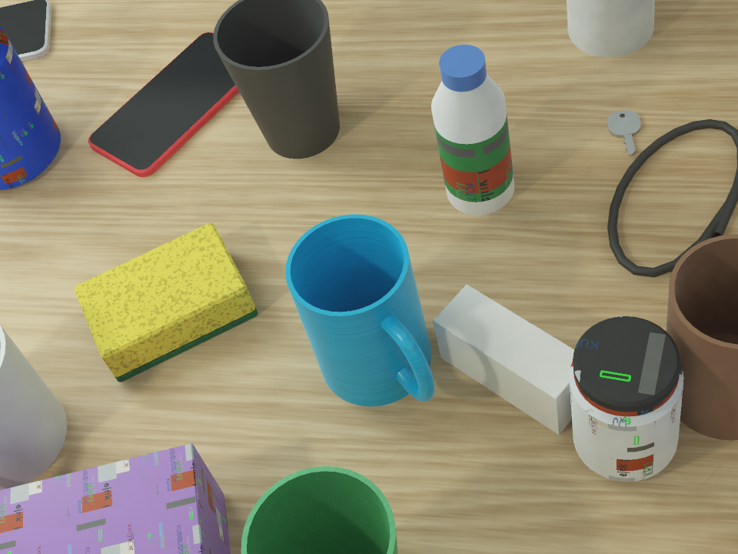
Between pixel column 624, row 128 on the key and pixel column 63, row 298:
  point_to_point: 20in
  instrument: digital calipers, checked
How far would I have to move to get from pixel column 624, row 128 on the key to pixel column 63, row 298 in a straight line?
20in
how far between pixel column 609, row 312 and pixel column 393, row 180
Roughly 9.2in
